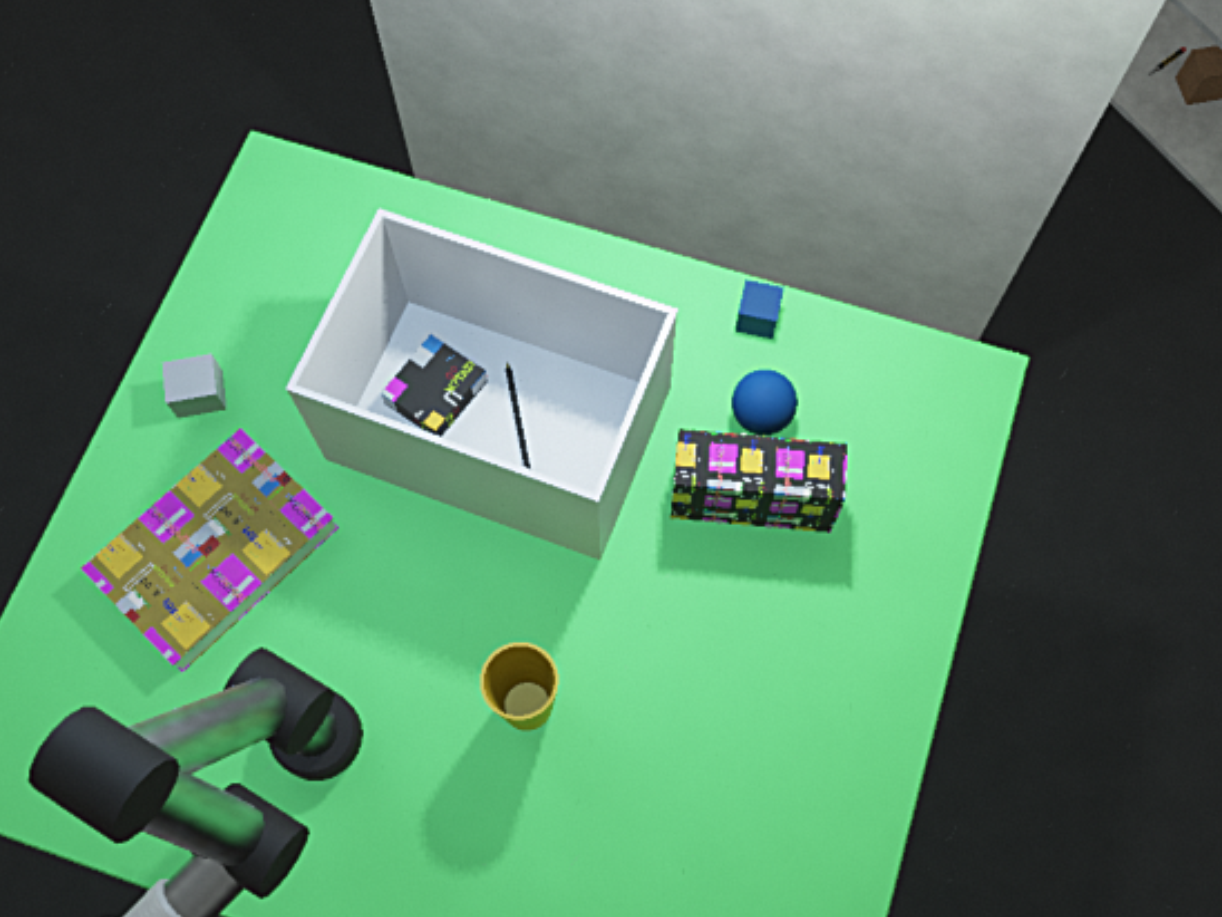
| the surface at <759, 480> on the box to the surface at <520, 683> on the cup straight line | 0.3 meters. |
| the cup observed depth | 1.26 meters. |
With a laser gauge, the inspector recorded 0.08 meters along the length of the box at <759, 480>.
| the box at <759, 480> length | 0.08 meters. |
